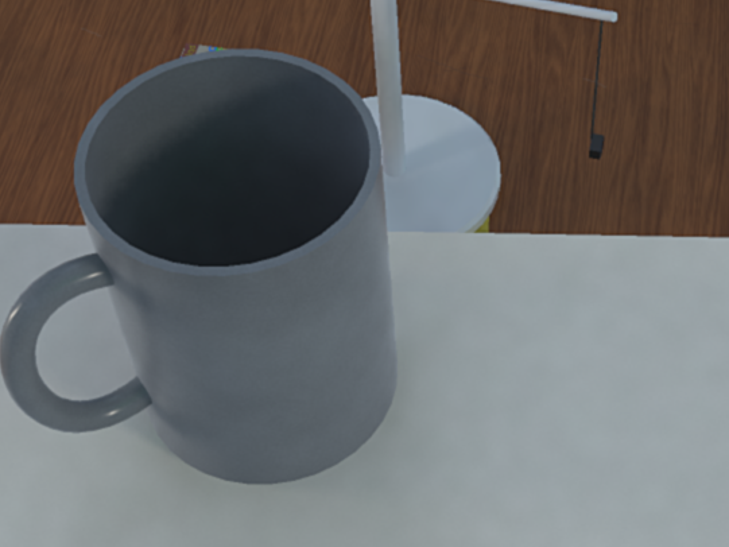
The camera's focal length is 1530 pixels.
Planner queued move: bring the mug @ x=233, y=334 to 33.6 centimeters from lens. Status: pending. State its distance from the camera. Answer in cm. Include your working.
True size: about 9.7 cm
Opposite edges: (84, 216), (392, 307)
Apparent size = sqrt((392 - 84)^2 + (307 - 216)^2) = 321 px
Distance from the camera = focal length * true size / apparent size = 1530 * 9.7 / 321 = 46.2 cm
